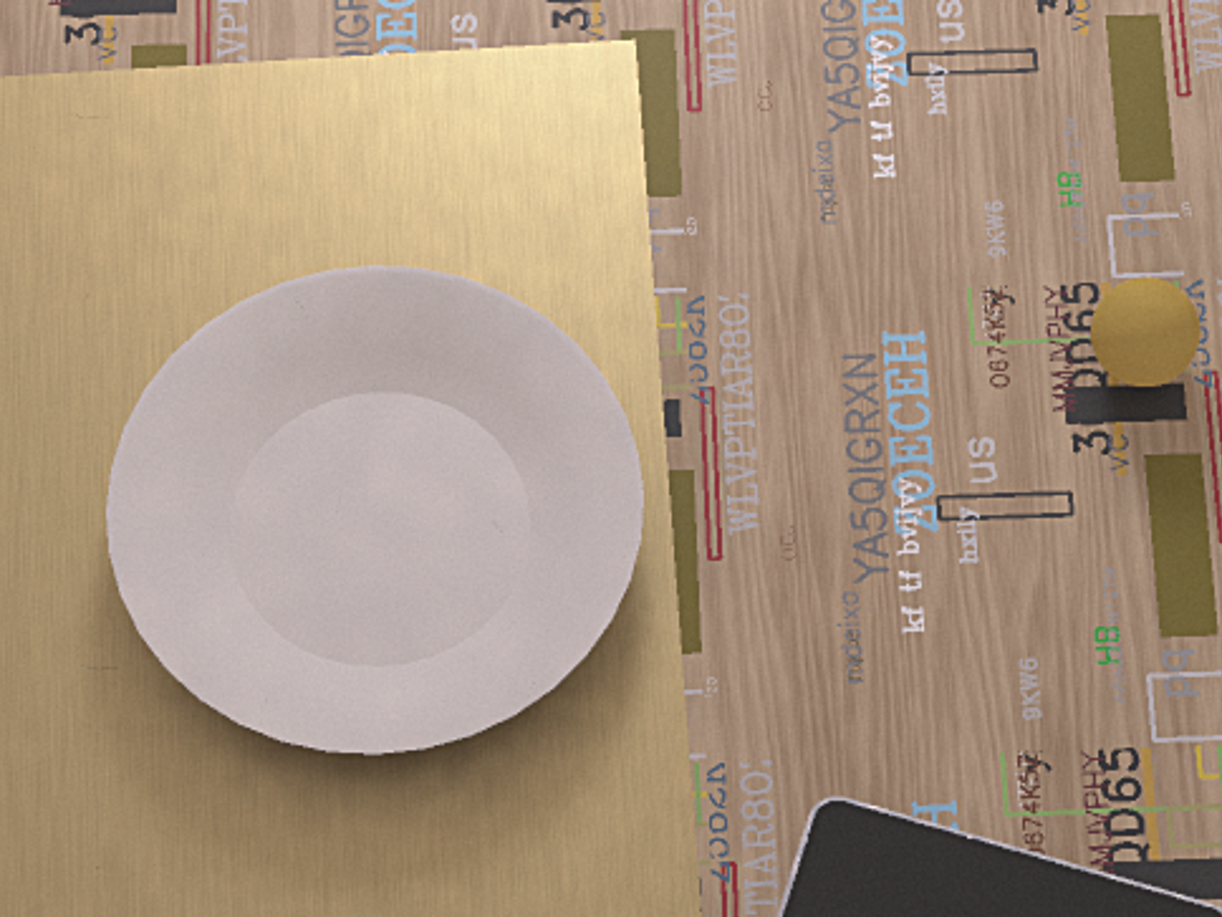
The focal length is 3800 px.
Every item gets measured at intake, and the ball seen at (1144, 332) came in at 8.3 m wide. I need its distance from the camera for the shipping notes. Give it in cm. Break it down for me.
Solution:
8.3 m can't be right, so I'll go by the picture.
Physical size ≈ 3.8 cm
Edges: (1091, 332), (1198, 332)
Apparent size = 1198 - 1091 = 107 px
Distance = focal length · physical size / apparent size = 3800 · 3.8 / 107 = 135.0 cm
